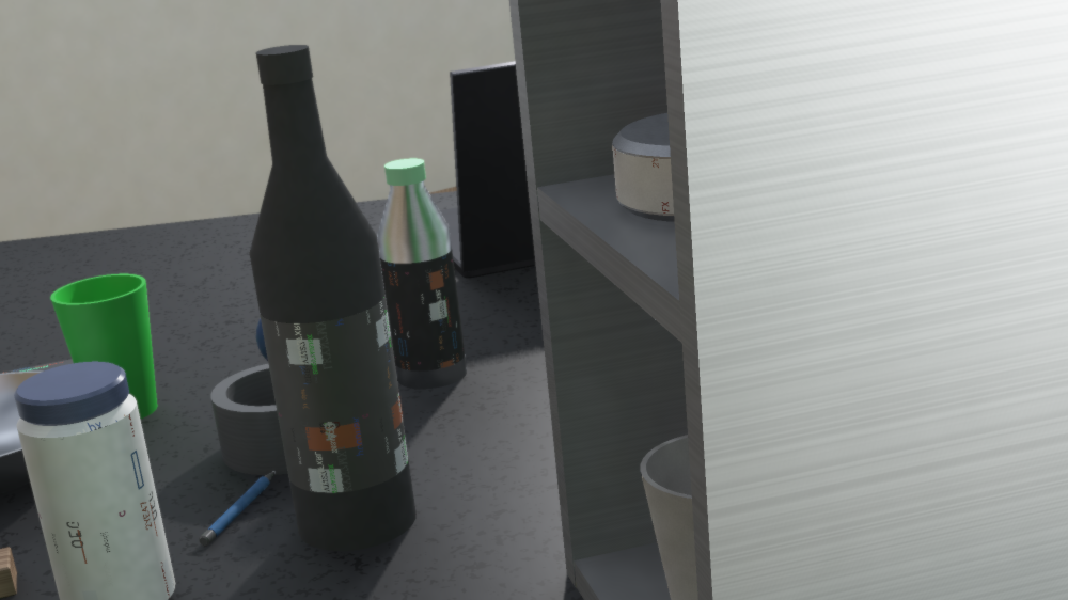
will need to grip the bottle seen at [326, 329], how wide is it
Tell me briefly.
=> Around 7.5 cm across.
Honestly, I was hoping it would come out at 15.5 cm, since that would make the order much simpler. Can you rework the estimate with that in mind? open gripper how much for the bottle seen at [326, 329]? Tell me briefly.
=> It's about 7.5 cm across.
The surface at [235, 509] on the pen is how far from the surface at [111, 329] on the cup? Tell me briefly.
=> The distance is about 22.4 cm.
